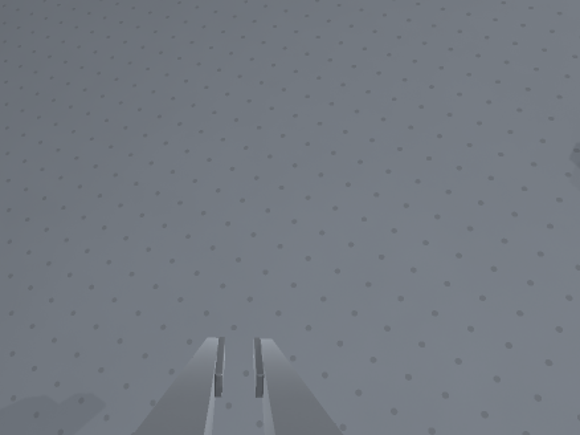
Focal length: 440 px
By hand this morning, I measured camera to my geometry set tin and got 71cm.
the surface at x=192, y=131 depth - 27.8cm
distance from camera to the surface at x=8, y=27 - 34.9cm
